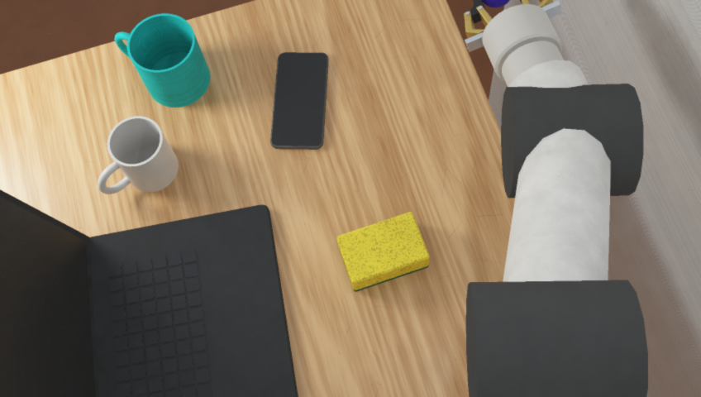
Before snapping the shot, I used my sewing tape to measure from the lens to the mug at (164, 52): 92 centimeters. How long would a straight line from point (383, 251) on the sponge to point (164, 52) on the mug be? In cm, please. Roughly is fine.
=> 33 centimeters
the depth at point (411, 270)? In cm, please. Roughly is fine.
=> Depth: 81 centimeters.
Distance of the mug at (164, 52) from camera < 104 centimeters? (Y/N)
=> Y
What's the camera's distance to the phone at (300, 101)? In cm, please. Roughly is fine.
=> 89 centimeters.
